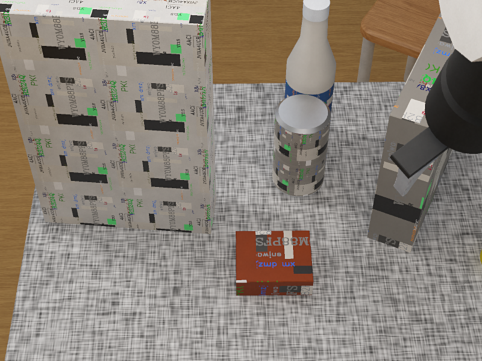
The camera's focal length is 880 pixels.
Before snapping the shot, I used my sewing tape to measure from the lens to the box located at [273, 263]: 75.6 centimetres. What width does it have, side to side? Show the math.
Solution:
Distance from the camera ≈ 75.6 cm (your figure)
Opposite edges: (236, 263), (311, 262)
Apparent size = √((311 − 236)² + (263 − 262)²) = 75 px
Physical size = distance from the camera × apparent size ÷ focal length = 75.6 × 75 ÷ 880 = 6.4 cm
